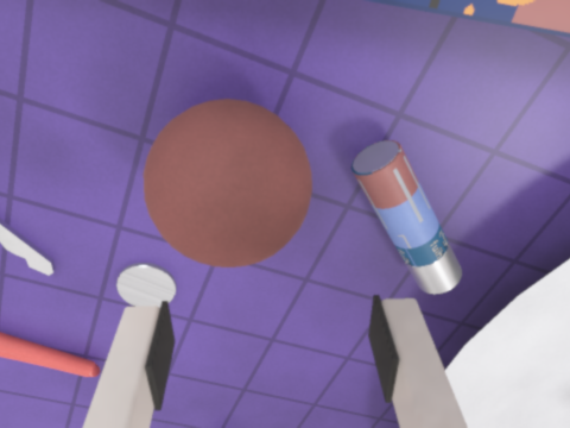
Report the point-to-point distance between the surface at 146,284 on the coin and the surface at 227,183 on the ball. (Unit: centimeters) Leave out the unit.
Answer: 7.4
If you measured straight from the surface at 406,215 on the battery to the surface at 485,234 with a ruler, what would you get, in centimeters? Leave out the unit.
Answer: 3.9
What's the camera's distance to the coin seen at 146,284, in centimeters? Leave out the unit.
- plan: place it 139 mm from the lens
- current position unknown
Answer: 15.2
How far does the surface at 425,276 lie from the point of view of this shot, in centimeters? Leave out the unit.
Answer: 14
